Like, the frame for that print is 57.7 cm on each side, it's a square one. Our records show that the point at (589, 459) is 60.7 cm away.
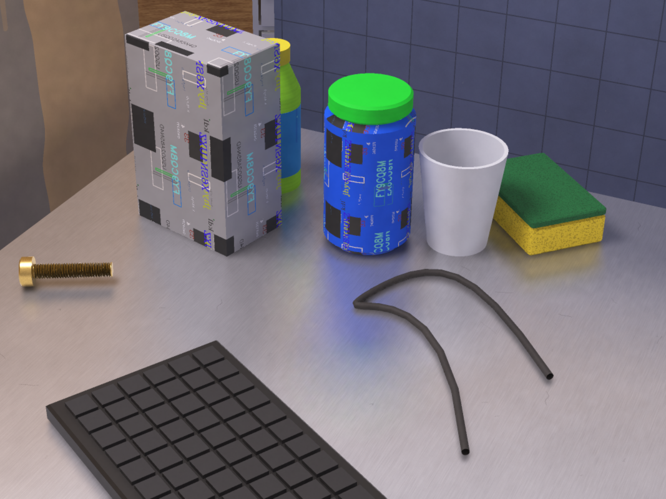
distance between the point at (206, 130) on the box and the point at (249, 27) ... 185.1 cm
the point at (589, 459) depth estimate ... 60.7 cm
